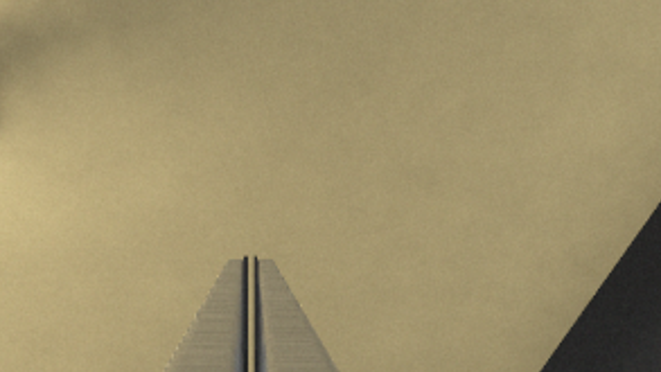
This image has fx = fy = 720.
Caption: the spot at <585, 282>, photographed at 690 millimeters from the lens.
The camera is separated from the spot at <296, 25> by 511 millimeters.
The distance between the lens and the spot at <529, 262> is 669 millimeters.
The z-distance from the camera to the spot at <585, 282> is 690 millimeters.
